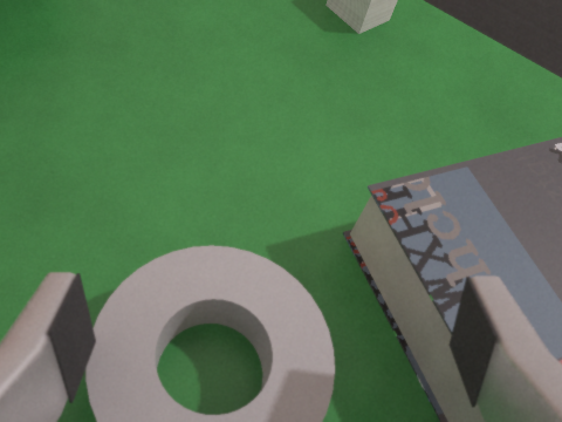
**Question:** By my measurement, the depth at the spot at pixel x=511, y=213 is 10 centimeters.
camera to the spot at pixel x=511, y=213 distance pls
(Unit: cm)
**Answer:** 10

